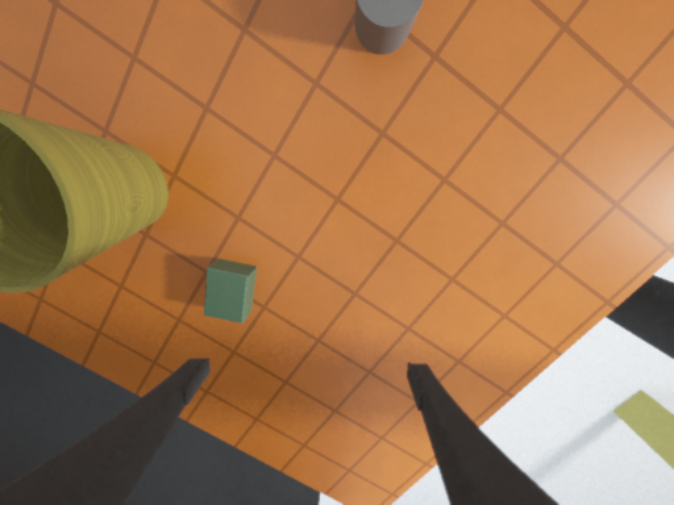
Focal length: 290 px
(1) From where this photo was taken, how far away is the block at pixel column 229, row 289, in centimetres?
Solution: roughly 21.4cm
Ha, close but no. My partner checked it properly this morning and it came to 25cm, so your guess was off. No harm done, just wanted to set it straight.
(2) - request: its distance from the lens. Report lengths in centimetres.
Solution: 25cm
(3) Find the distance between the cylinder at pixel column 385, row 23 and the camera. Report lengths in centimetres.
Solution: roughly 17cm
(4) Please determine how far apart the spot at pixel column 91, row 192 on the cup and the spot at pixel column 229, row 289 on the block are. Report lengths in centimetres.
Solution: roughly 11.8cm
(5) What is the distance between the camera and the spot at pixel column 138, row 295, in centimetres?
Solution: roughly 28.6cm
